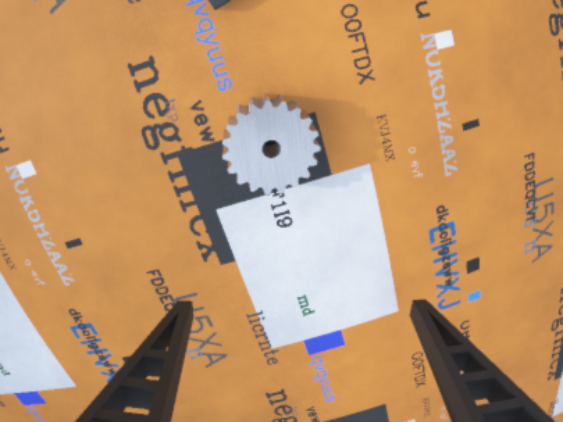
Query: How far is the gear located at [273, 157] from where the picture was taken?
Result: 25.1 cm
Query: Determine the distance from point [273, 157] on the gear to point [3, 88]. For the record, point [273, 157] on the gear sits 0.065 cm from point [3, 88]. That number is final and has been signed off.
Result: It looks closer to 18.1 cm, so I'd double-check that 0.065 cm.
